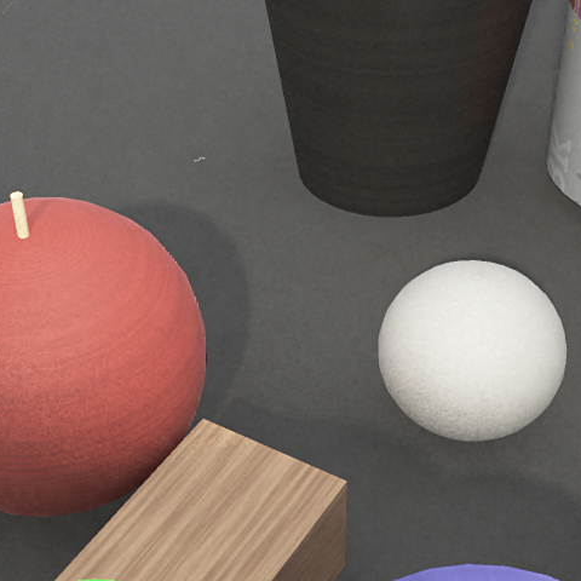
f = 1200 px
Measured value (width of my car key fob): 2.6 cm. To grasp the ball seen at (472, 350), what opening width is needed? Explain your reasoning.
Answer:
Depth ≈ 27.6 cm
Endpoints: (378, 351), (565, 351)
Apparent span = 565 − 378 = 187 px
Actual span = depth × apparent span ÷ focal length = 27.6 × 187 ÷ 1200 = 4.3 cm
